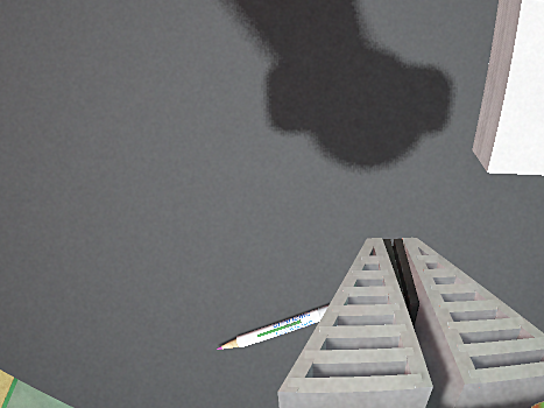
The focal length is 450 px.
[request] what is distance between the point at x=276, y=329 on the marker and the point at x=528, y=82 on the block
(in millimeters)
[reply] 339 millimeters.
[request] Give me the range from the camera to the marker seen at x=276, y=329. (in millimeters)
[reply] 460 millimeters.
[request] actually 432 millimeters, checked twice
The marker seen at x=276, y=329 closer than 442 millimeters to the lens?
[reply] Yes.
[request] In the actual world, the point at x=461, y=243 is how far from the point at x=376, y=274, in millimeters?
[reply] 316 millimeters.
